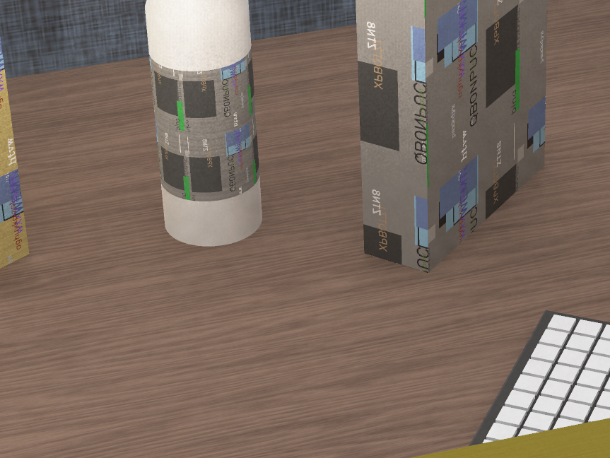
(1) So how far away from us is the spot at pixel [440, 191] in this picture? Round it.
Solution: 1.5 metres
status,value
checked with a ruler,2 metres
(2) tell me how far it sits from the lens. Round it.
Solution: 2 metres
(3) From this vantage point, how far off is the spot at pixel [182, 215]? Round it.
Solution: 2.1 metres
